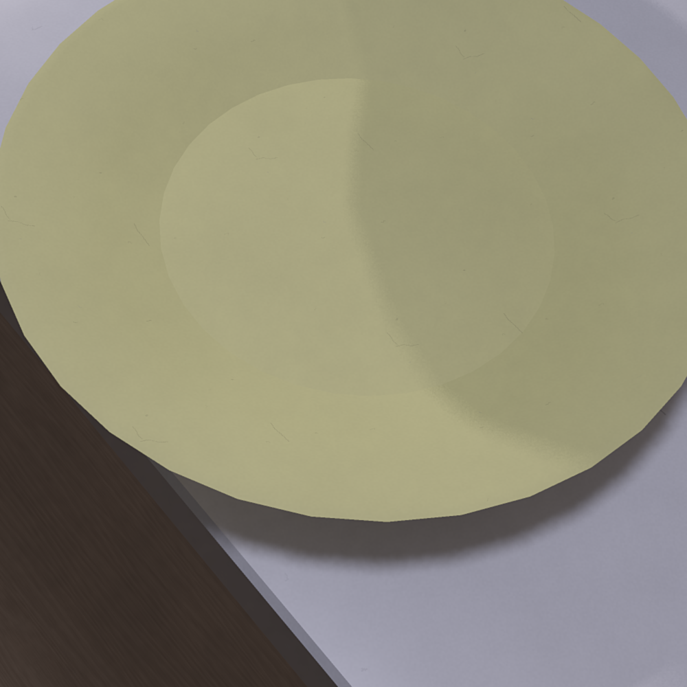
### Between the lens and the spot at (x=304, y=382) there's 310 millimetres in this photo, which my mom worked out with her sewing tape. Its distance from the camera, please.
310 millimetres

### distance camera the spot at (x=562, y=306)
326 millimetres

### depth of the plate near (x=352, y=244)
335 millimetres

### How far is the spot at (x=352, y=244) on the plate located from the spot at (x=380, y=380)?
46 millimetres

